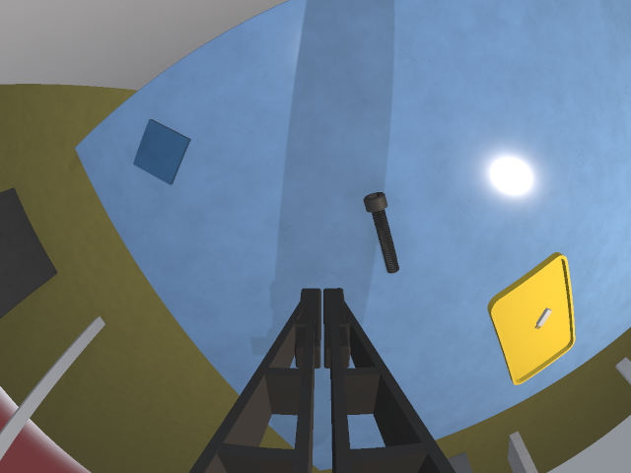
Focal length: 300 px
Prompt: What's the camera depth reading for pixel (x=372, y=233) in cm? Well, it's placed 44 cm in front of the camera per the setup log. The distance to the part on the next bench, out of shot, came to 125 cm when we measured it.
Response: 44 centimetres

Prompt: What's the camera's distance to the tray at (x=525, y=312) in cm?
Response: around 49.2 centimetres

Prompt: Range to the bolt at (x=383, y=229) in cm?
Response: around 41.3 centimetres

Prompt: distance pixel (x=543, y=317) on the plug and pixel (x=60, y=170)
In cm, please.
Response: around 179.6 centimetres

